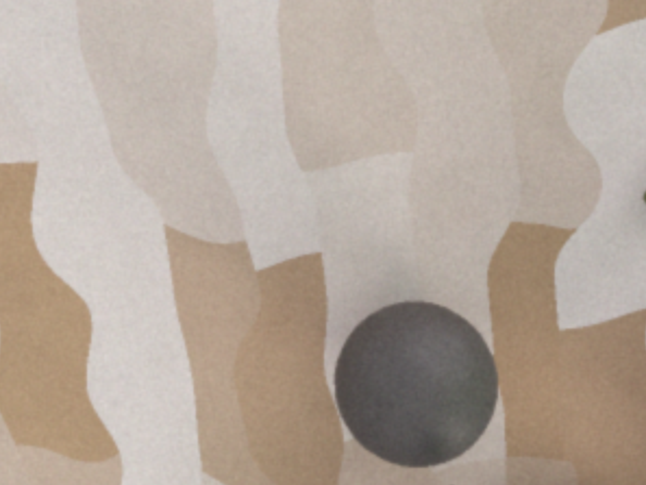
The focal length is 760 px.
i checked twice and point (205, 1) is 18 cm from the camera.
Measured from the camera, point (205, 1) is 18 cm away.
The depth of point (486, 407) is 17.6 cm.
